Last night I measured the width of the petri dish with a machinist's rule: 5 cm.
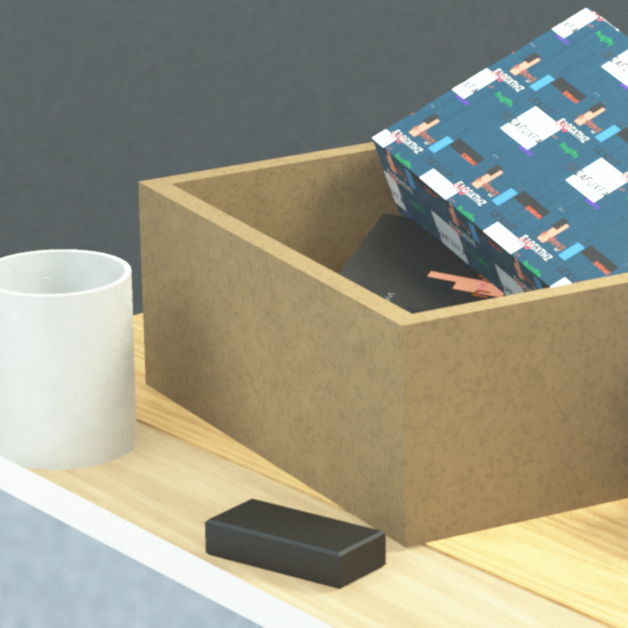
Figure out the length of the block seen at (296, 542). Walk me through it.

Depth ≈ 219.9 cm
Edges: (206, 521), (384, 565)
Size in the image = √((384 − 206)² + (565 − 521)²) = 183 px
Focal length ≈ 4330 px
True size = depth × size in the image ÷ focal length = 219.9 × 183 ÷ 4330 = 9.3 cm
